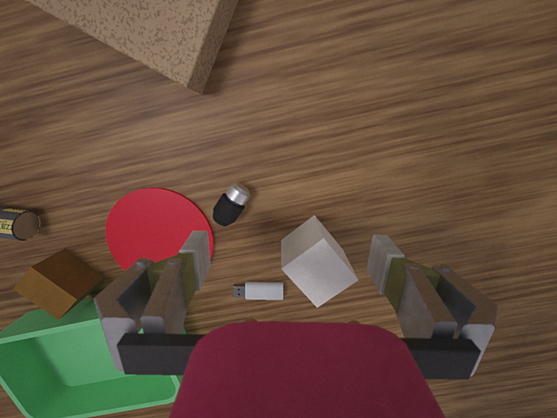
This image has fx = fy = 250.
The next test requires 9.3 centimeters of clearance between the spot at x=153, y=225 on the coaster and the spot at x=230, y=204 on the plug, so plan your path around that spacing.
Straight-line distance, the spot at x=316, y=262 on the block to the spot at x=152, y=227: 14.9 centimeters.
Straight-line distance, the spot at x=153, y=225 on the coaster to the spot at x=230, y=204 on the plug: 8 centimeters.
